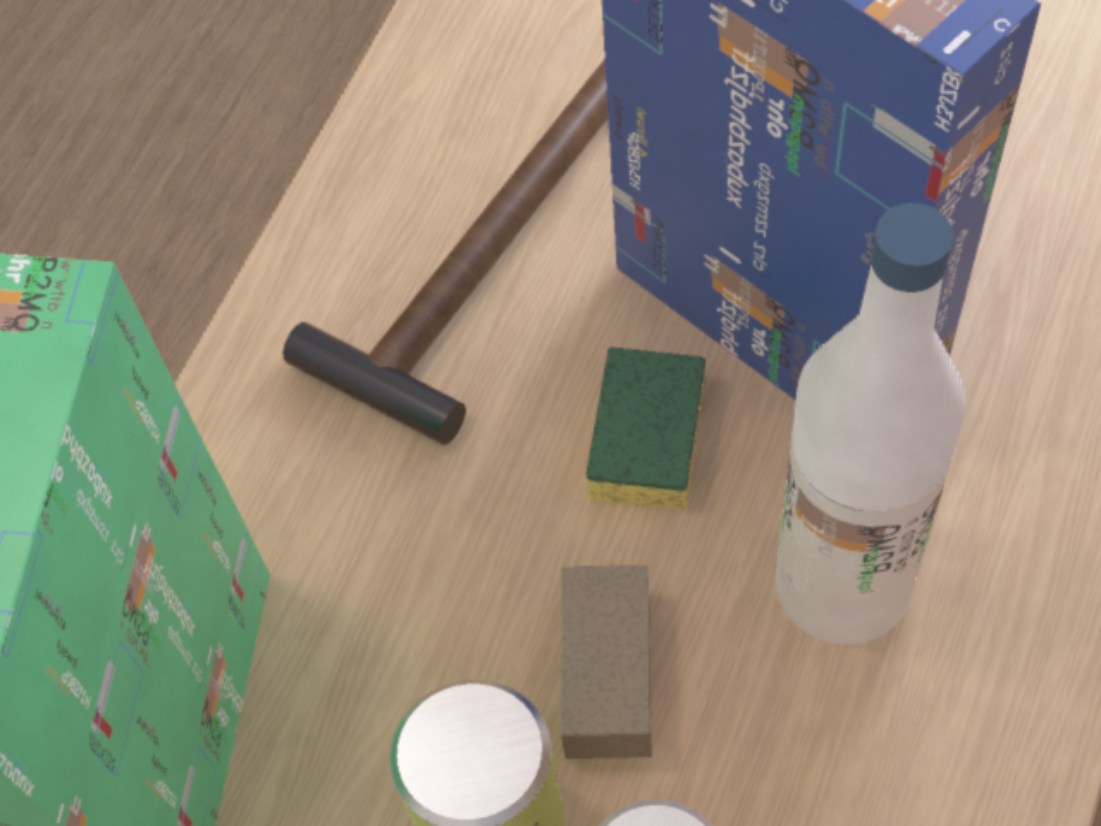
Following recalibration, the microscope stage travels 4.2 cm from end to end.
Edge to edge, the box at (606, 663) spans 4.6 cm.
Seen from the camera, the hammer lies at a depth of 96.6 cm.
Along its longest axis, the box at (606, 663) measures 10.2 cm.
